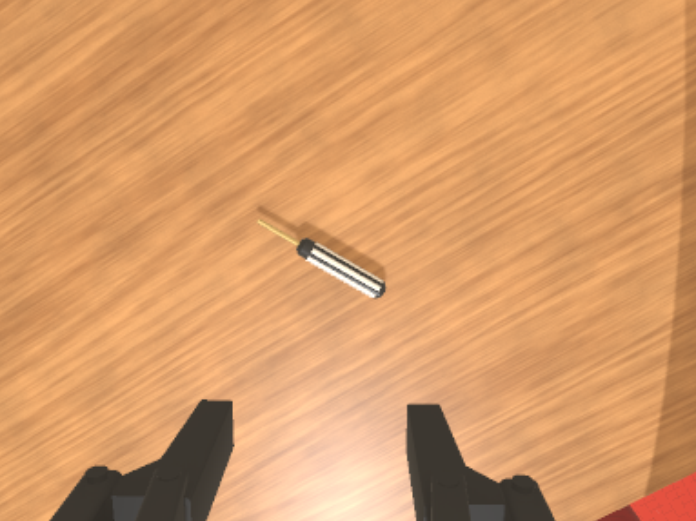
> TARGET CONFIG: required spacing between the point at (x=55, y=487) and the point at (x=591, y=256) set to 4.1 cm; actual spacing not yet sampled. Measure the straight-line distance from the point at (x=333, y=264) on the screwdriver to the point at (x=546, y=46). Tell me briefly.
That's roughly 20.7 cm.
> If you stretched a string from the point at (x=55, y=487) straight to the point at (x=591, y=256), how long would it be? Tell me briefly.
Roughly 46.4 cm in a straight line.
